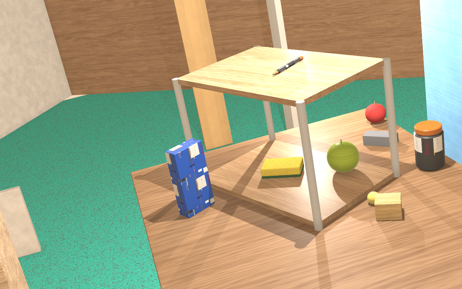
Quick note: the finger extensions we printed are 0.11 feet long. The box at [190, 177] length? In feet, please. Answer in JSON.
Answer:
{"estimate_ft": 0.6}
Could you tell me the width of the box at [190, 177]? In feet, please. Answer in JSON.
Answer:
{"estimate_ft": 0.3}
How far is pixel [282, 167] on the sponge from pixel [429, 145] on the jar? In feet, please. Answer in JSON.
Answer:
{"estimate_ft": 1.2}
